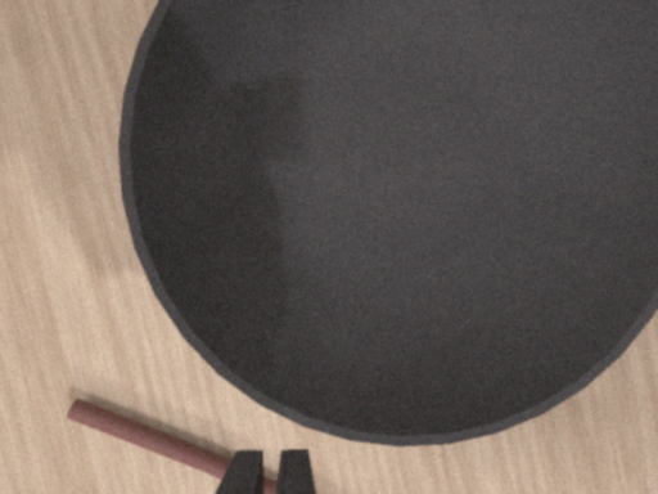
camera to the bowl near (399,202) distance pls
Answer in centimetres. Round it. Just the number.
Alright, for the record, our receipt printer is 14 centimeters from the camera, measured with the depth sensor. 16
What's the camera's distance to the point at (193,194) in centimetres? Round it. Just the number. 14
